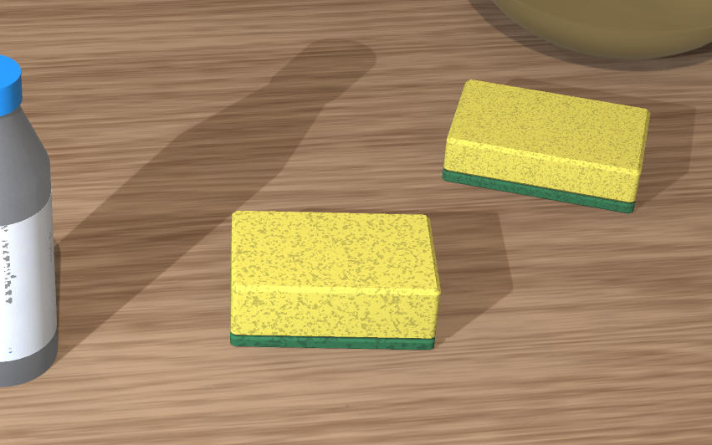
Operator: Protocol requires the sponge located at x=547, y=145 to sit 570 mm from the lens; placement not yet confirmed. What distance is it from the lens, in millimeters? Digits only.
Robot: 915
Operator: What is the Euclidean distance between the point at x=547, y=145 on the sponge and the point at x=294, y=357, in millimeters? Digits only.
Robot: 198
